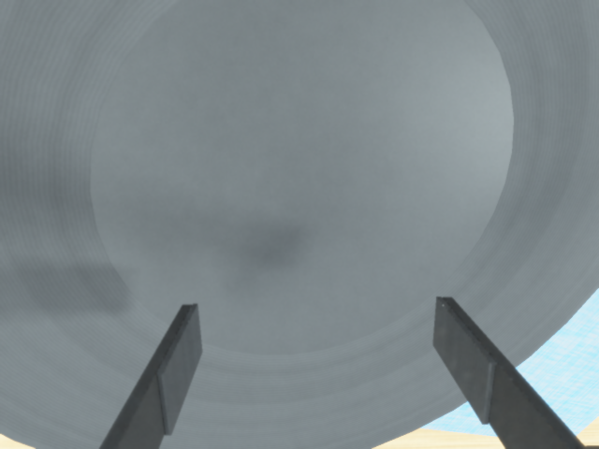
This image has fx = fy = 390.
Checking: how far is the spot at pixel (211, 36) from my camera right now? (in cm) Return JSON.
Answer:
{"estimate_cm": 10.1}
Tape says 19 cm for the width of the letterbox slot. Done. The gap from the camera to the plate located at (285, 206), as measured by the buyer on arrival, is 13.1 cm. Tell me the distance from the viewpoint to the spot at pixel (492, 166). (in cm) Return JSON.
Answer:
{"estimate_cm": 14.4}
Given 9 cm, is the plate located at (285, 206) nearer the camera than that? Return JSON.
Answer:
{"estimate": false}
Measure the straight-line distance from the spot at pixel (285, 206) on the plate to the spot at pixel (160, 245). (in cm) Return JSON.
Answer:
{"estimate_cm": 4.2}
